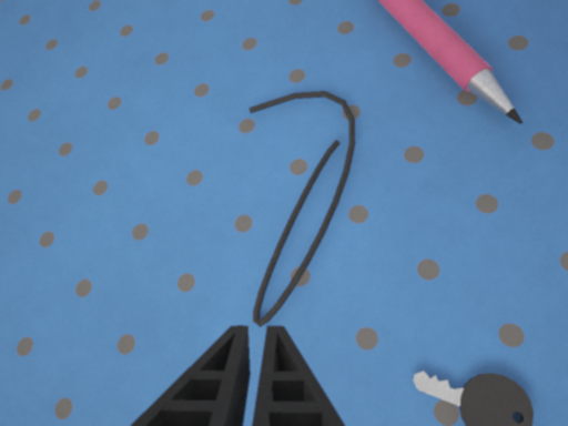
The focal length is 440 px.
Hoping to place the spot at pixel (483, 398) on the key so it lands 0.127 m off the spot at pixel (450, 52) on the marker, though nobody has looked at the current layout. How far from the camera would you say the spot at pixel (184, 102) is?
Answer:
0.266 m.
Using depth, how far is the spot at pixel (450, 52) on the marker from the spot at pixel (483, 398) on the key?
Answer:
0.161 m.
